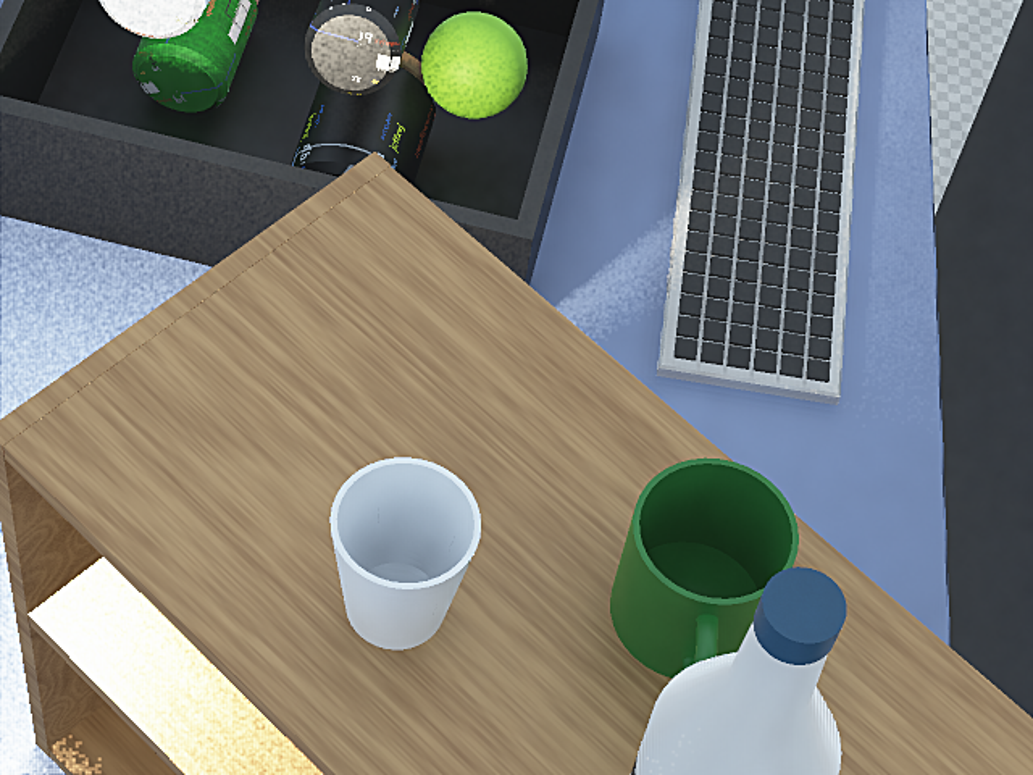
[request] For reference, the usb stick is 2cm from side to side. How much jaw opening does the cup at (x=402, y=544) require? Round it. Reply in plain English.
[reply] Around 7cm across.
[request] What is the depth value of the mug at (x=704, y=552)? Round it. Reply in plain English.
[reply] 119cm.
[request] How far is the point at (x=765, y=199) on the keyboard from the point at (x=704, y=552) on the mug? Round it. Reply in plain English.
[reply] It comes to 64cm.
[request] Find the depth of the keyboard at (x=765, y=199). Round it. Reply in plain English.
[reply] 178cm.
